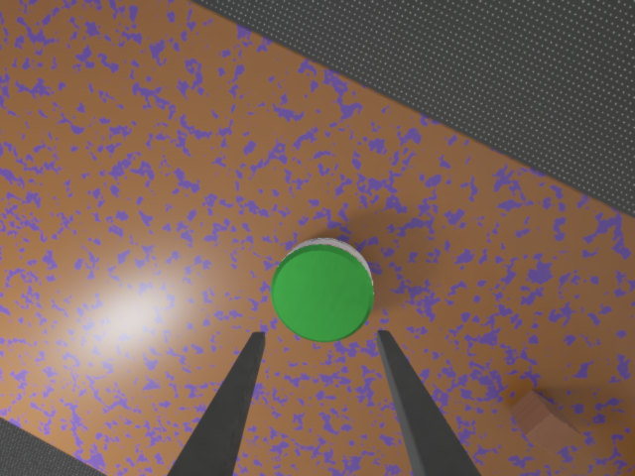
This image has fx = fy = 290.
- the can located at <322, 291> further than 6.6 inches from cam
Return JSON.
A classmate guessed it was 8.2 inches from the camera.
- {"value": true}
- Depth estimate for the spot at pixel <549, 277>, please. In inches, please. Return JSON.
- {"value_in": 9.4}
